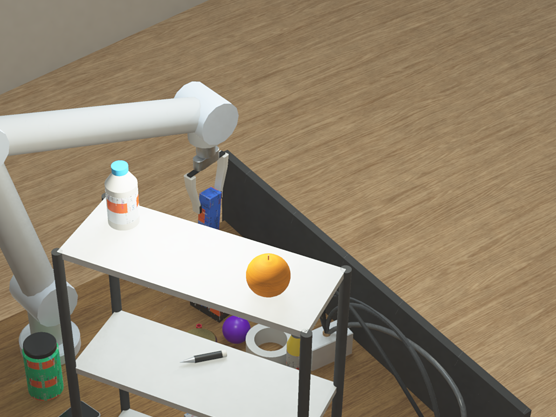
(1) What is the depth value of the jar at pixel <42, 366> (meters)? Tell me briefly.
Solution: I'd say 2.78 m.
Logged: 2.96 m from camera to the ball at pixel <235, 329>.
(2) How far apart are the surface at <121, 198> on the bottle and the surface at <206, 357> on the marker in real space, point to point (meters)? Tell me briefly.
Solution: It comes to 0.39 m.
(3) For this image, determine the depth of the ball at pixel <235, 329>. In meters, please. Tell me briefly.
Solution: That's 2.96 m.
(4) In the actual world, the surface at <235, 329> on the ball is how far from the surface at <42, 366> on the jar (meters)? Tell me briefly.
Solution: It comes to 0.45 m.
